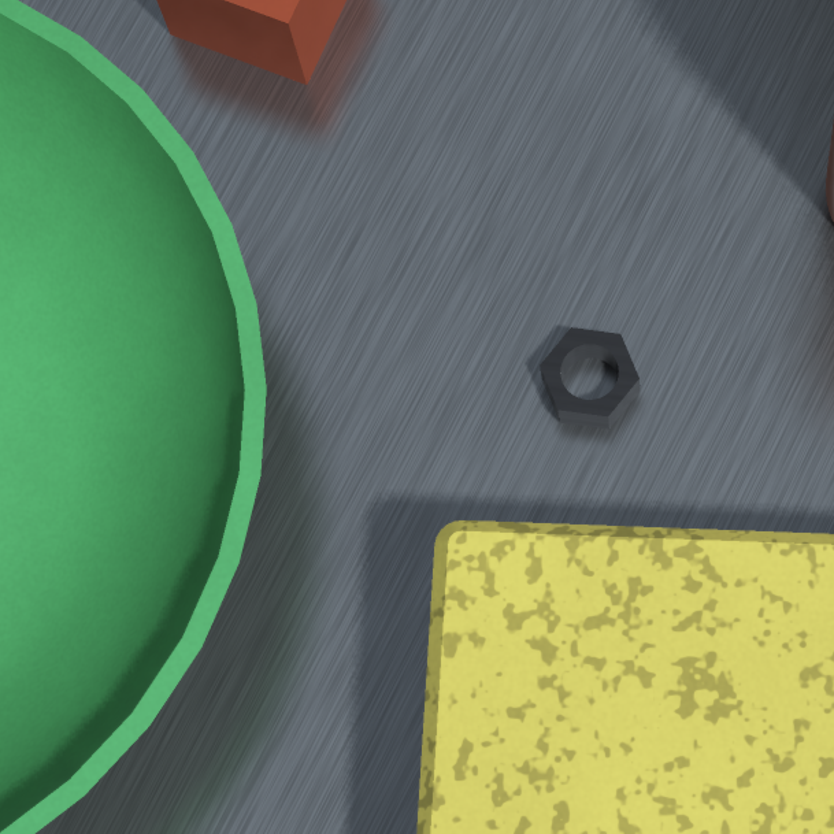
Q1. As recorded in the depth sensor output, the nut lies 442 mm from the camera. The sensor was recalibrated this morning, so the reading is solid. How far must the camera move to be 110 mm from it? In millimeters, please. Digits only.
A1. 332

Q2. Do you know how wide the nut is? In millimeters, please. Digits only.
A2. 13

